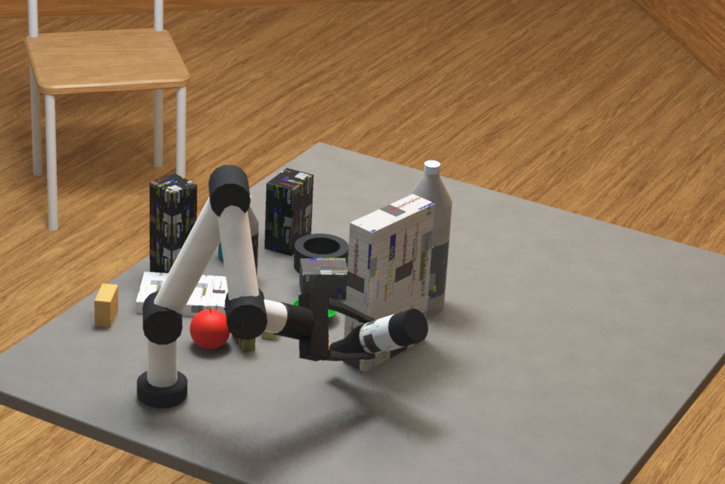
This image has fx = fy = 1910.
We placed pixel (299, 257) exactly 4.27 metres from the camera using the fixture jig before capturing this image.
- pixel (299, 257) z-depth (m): 4.27
